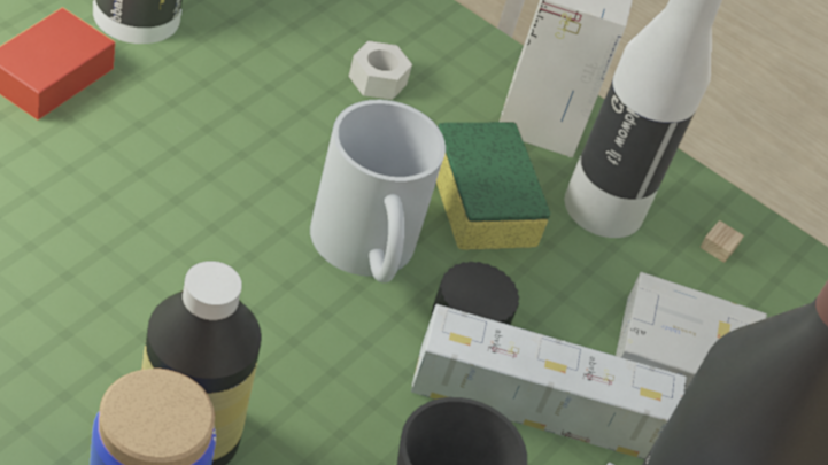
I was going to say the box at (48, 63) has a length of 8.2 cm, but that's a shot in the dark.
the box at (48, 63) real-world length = 8.4 cm
